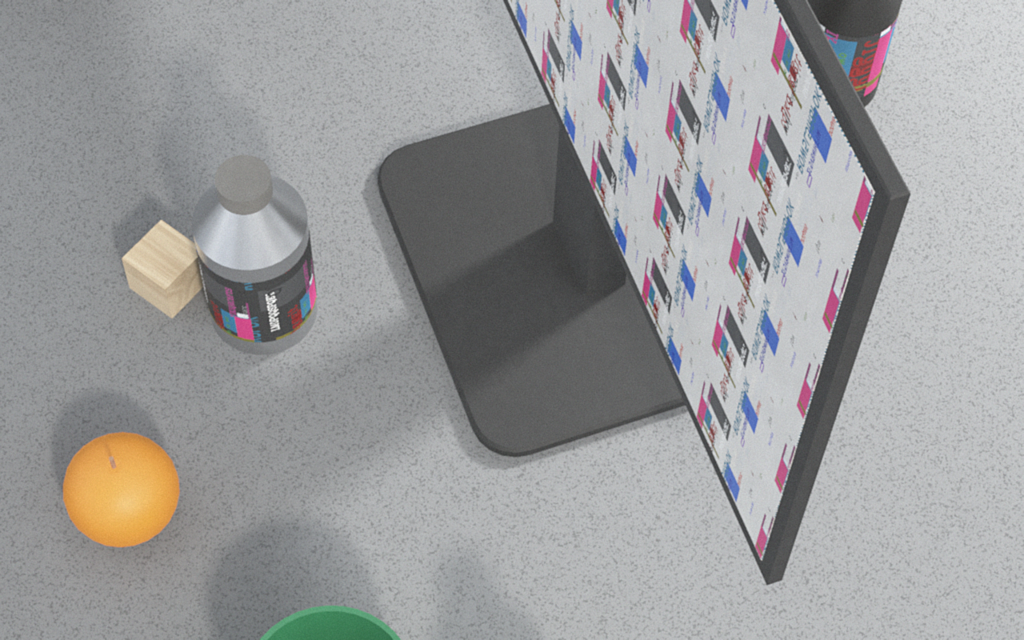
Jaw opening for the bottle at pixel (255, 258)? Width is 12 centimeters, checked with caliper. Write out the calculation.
Actual span = 12.0 cm, as given
No estimate is needed, so the answer is 12.0 cm.
